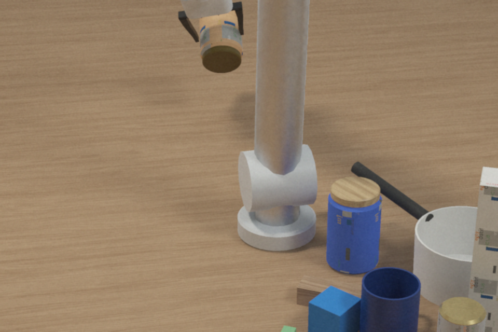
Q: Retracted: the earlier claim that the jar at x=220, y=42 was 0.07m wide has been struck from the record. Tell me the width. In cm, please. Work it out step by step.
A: Distance ≈ 234.9 cm
Edges: (200, 43), (241, 41)
Span in pixels = √((241 − 200)² + (43 − 41)²) = 41 px
Focal length ≈ 1180 px
Real span = distance × span in pixels ÷ focal length = 234.9 × 41 ÷ 1180 = 8.2 cm
